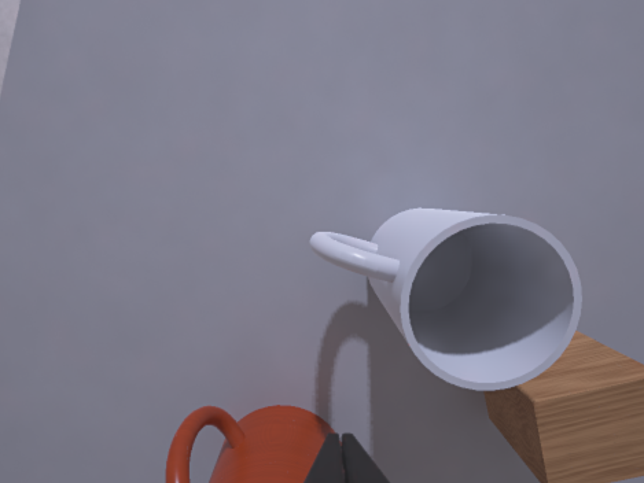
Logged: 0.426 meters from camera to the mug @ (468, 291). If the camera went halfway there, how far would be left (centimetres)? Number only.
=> 21.3
